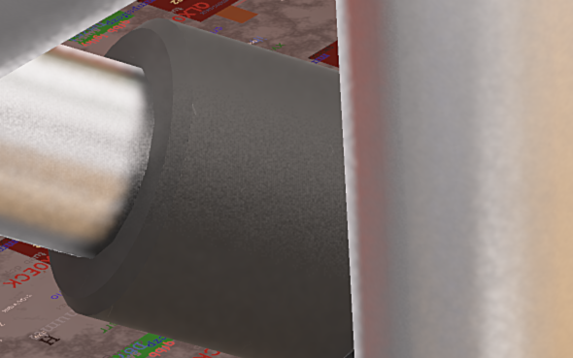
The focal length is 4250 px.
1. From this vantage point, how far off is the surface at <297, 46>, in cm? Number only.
324.6
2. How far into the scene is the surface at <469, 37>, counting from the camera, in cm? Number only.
55.3
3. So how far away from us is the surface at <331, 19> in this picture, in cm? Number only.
328.3
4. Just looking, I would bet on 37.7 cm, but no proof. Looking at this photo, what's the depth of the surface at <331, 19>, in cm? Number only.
328.3
